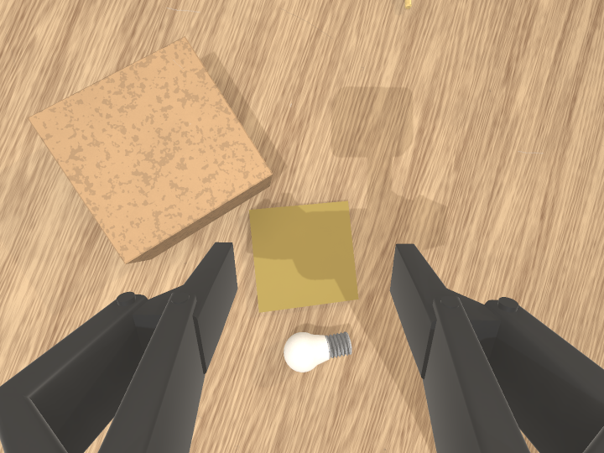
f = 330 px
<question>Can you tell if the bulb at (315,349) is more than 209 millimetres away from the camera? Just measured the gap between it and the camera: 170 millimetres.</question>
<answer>Nope</answer>
